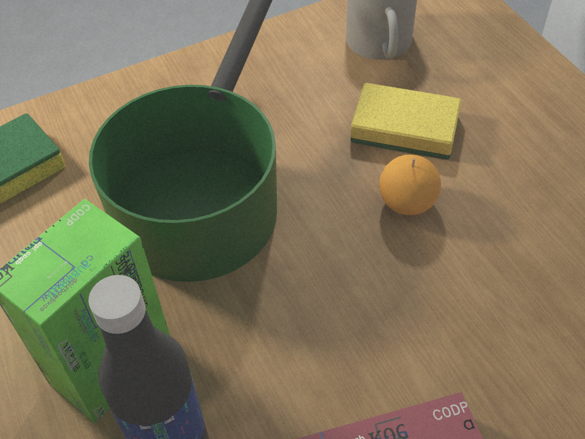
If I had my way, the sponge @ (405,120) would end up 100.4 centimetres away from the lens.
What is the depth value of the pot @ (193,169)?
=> roughly 81 centimetres
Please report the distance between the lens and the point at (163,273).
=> roughly 72.4 centimetres
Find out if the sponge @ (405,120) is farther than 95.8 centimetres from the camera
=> no
